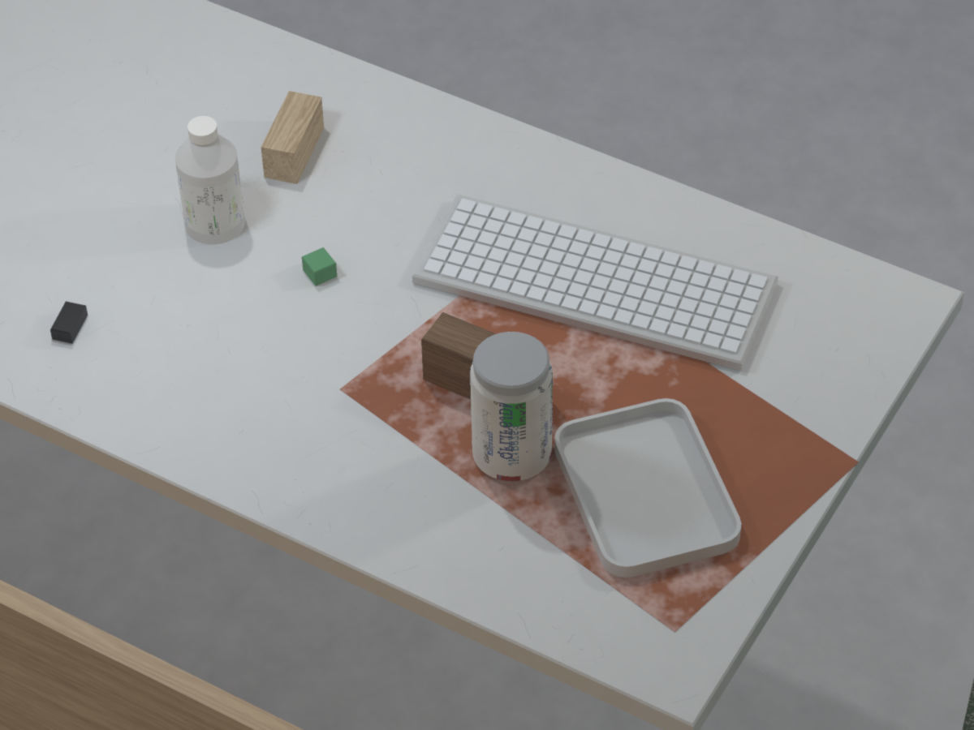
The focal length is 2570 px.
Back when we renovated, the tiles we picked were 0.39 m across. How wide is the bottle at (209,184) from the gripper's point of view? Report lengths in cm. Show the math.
Distance ≈ 267.2 cm
Edges: (179, 183), (239, 176)
Span in the image = √((239 - 179)² + (183 - 176)²) = 60 px
Physical span = distance × span in the image / focal length = 267.2 × 60 / 2570 = 6.2 cm
